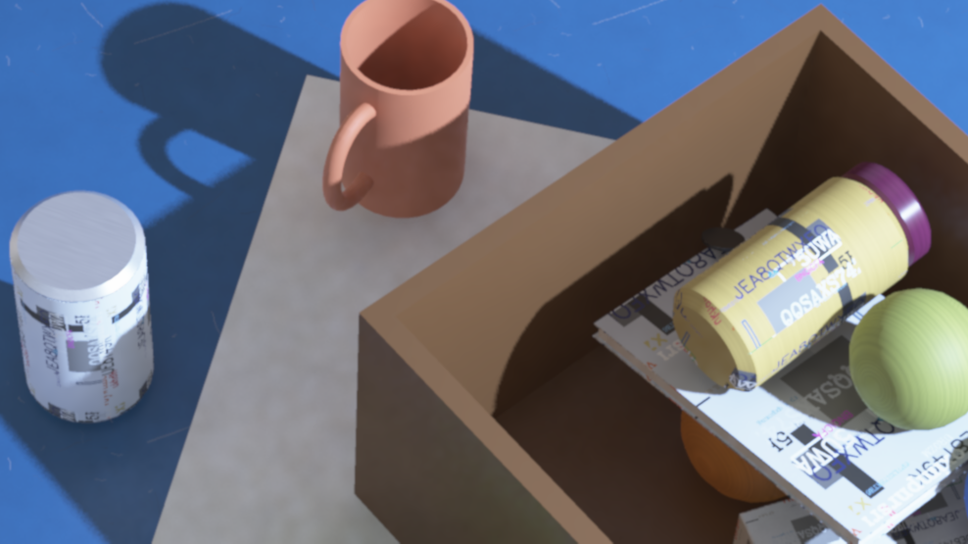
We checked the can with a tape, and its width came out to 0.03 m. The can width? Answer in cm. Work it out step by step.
Actual size ≈ 3.0 cm (your figure)
No estimate is needed, so the answer is 3.0 cm.
